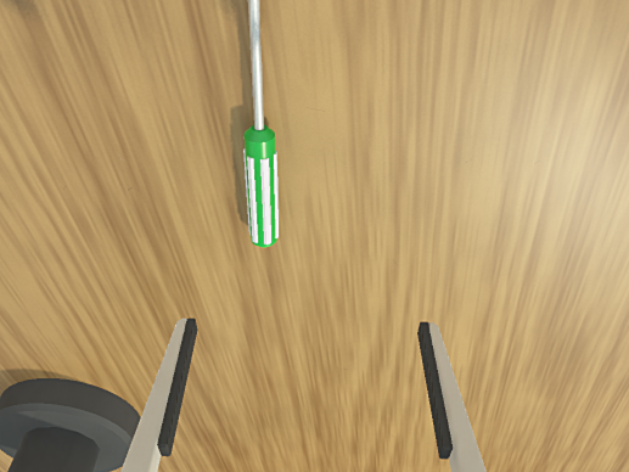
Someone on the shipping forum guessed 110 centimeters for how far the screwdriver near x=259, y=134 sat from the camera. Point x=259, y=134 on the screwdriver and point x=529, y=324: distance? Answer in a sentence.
The direct distance between point x=259, y=134 on the screwdriver and point x=529, y=324 works out to 17.8 centimeters.
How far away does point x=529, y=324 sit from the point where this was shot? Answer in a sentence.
The distance between the lens and point x=529, y=324 is 27.7 centimeters.
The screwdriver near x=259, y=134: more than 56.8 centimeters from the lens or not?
No
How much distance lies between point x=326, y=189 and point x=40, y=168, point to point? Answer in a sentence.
In the real scene, point x=326, y=189 and point x=40, y=168 are separated by 11.7 centimeters, point to point.
